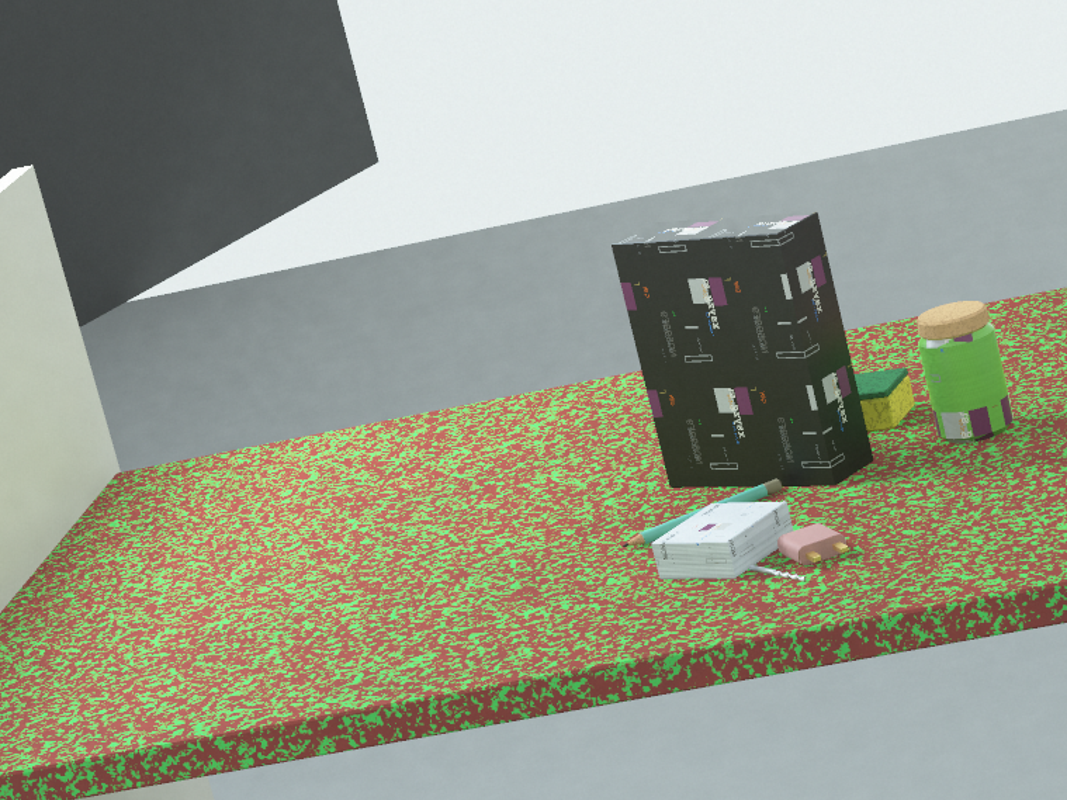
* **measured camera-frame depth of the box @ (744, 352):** 3.06 m.
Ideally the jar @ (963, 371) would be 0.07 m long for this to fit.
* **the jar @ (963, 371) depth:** 3.05 m.
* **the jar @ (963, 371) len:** 0.11 m.
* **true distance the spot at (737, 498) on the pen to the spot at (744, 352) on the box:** 0.12 m.
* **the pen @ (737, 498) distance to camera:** 3.05 m.
